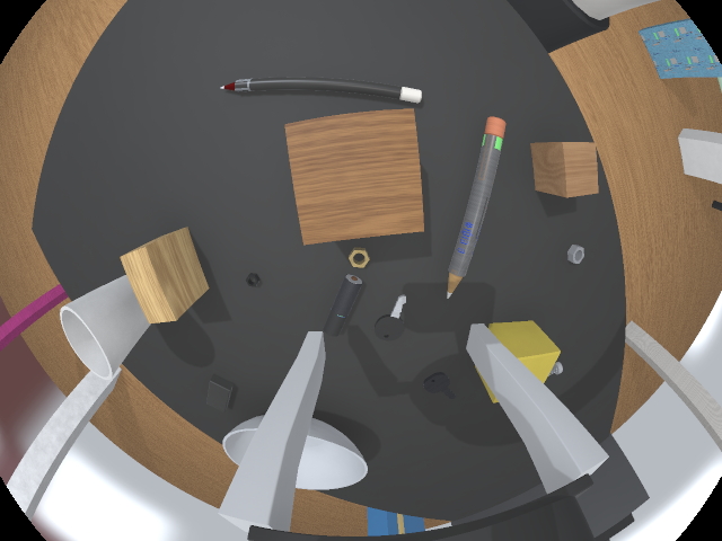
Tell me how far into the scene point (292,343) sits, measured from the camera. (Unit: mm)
Roughly 219 mm.
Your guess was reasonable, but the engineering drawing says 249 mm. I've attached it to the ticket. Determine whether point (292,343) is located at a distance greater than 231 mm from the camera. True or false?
true
